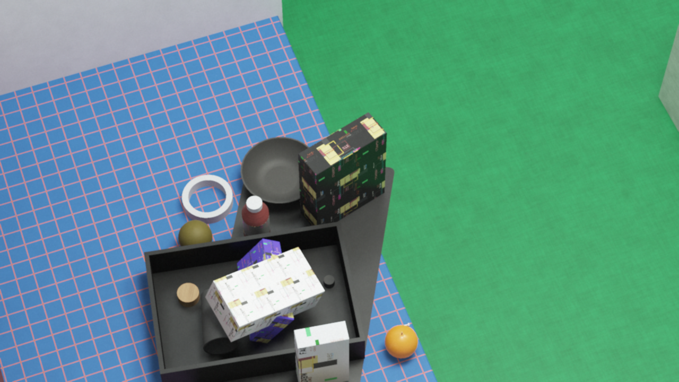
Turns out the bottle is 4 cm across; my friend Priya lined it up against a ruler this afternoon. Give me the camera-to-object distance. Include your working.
Actual size = 4.0 cm, as given
Edge pixels: (241, 216), (268, 214)
Size in the image = √((268 - 241)² + (216 - 214)²) = 27 px
Focal length ≈ 1620 px
Distance = focal length × actual size / size in the image = 1620 × 4.0 / 27 = 240.0 cm
